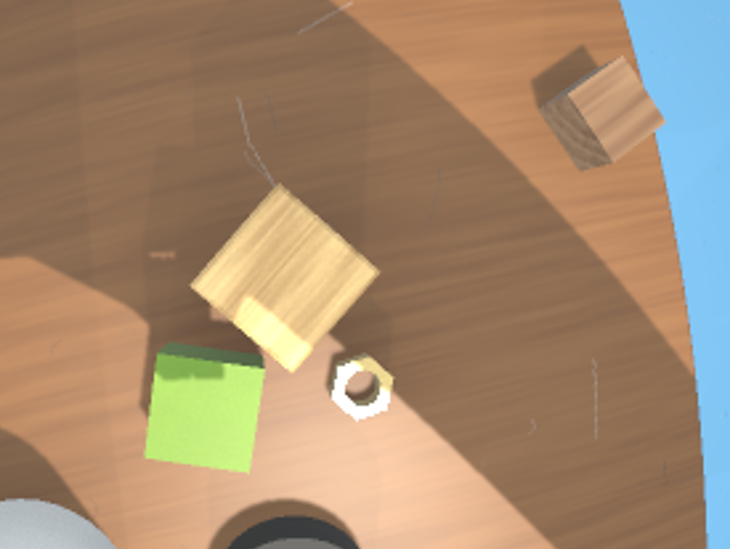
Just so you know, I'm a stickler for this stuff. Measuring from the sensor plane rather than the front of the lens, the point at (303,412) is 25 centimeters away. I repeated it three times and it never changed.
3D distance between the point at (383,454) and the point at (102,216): 13 centimeters
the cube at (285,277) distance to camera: 21 centimeters
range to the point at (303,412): 25 centimeters
